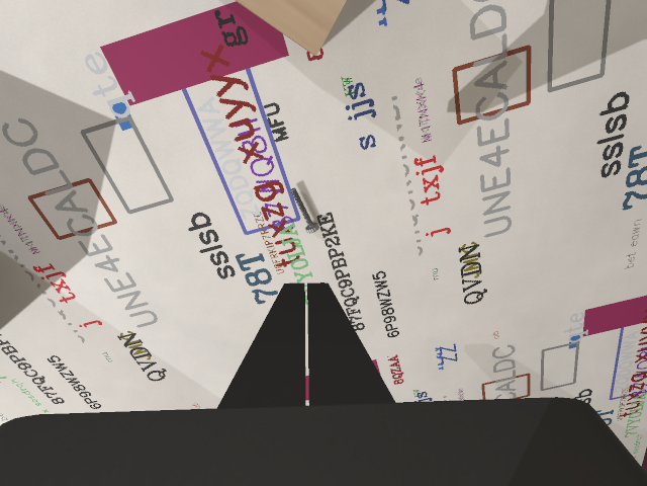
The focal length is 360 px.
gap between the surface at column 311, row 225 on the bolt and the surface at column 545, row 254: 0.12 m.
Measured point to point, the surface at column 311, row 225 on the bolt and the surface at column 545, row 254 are 0.12 m apart.
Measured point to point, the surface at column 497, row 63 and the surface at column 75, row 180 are 0.18 m apart.
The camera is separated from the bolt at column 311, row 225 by 0.16 m.
